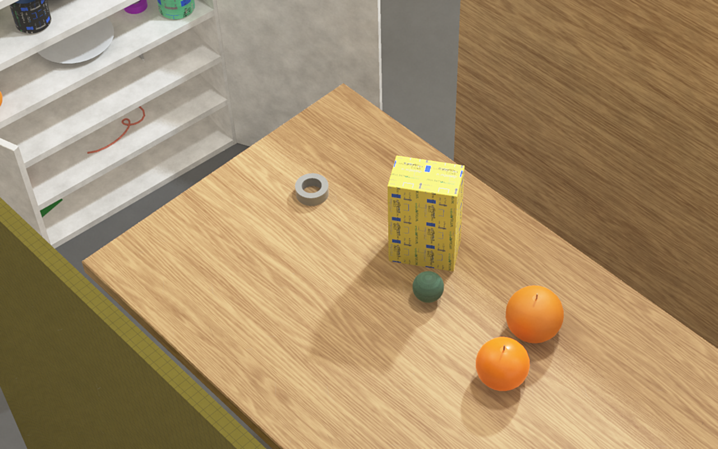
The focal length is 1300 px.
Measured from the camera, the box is 1.86 metres away.
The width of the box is 0.11 metres.
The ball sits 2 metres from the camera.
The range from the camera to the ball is 2 metres.
